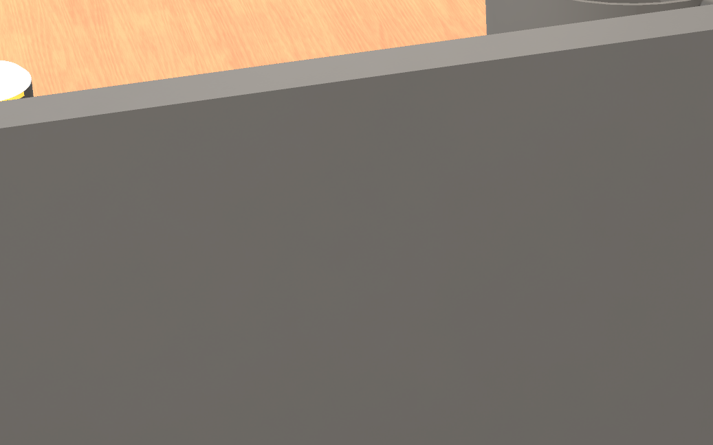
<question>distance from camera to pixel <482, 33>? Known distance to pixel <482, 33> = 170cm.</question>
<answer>It's 170cm, as stated.</answer>
